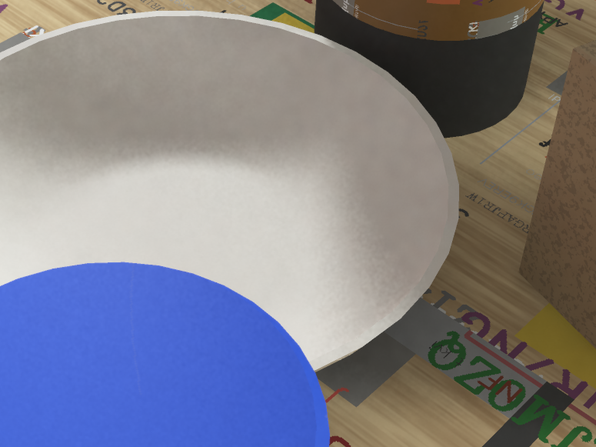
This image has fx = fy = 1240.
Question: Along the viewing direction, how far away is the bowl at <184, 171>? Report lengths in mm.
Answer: Approx. 390 mm

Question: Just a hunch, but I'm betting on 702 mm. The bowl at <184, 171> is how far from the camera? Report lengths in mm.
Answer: Approx. 390 mm

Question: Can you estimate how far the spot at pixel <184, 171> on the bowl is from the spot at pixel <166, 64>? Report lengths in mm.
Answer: Approx. 39 mm

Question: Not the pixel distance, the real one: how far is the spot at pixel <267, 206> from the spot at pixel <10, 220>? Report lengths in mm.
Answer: Approx. 77 mm

